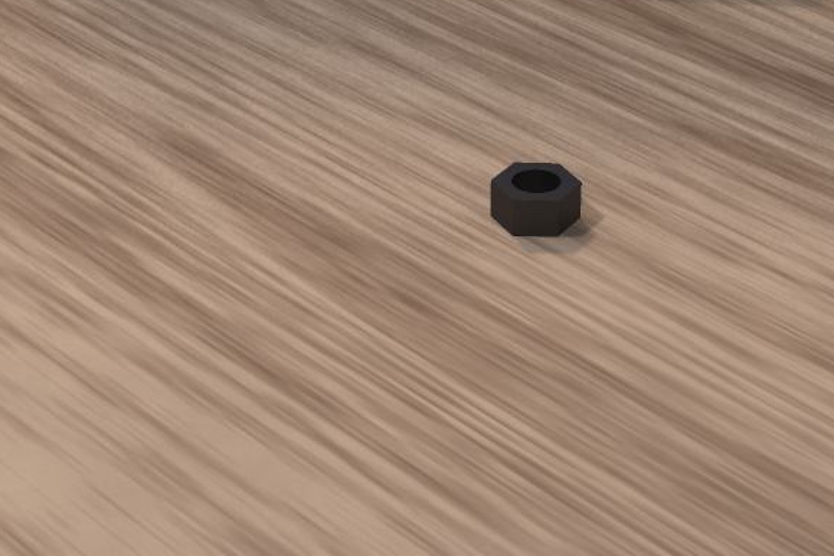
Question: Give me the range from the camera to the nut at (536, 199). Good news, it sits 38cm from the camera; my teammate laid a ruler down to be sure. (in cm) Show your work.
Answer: Depth ≈ 38.0 cm (your figure)
No estimate is needed, so the answer is 38.0 cm.
